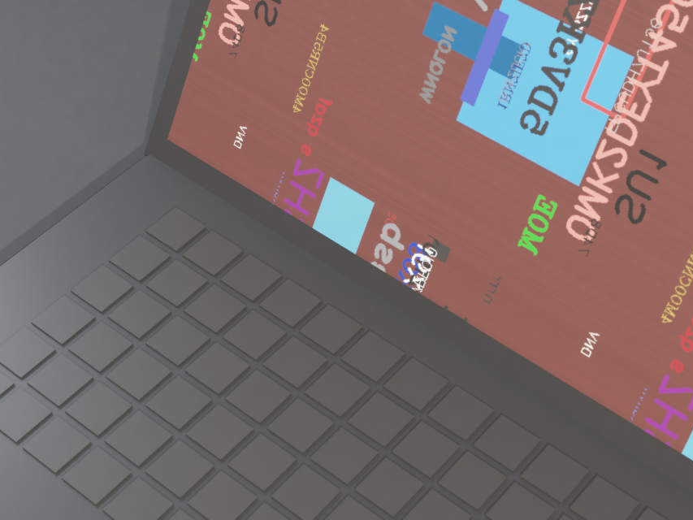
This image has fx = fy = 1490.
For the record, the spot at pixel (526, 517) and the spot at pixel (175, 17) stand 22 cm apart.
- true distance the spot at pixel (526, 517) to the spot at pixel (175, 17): 22 cm.
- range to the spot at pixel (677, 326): 35 cm.
